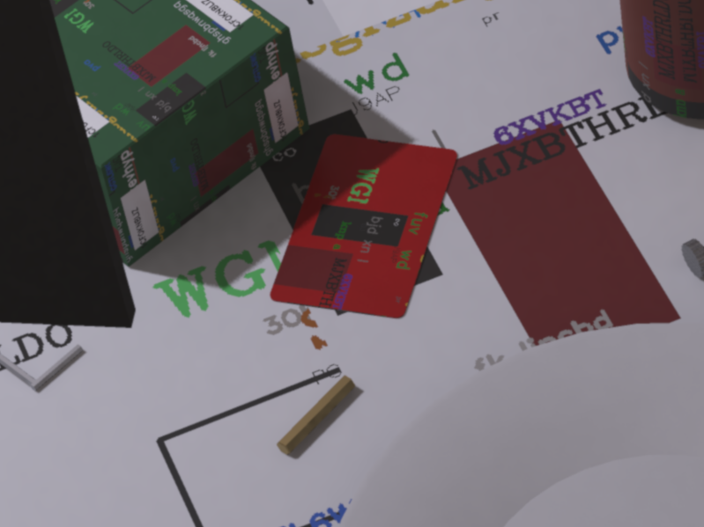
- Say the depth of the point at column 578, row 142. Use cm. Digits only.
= 134.4
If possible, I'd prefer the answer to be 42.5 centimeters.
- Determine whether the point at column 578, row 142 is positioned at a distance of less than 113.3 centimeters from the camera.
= No
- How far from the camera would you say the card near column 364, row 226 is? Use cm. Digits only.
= 132.8
